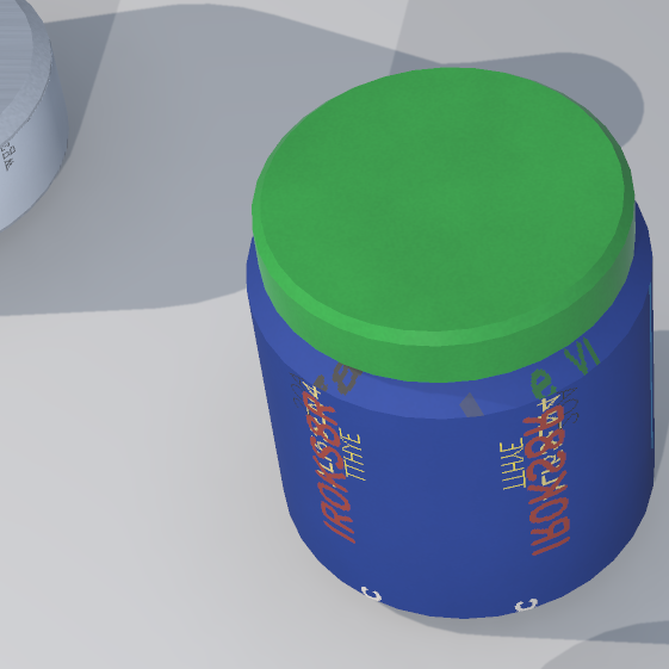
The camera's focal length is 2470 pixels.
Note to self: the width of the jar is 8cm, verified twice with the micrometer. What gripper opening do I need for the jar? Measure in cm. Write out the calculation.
Actual span ≈ 8.0 cm (from the question)
So the width is 8.0 cm.
